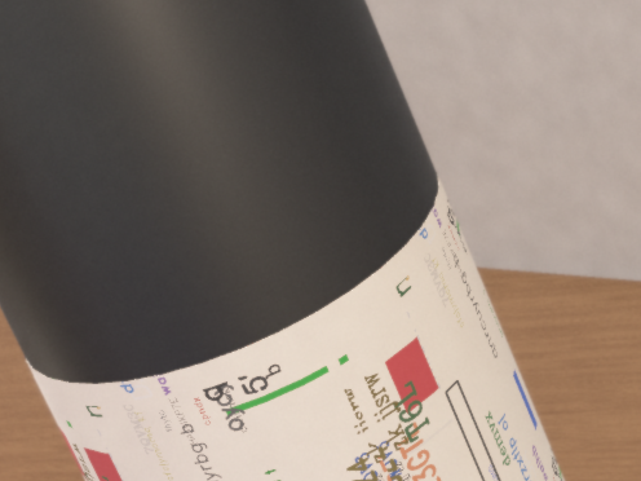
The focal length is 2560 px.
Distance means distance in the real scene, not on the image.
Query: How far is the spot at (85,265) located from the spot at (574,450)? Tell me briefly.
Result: They're about 3189 millimetres apart.
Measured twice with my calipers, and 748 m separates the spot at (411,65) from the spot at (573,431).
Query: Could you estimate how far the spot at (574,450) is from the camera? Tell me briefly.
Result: Roughly 3607 millimetres from the viewpoint.
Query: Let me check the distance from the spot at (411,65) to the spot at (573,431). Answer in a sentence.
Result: I think there's been a mix-up: it looks like 748 millimetres, not 748 m.
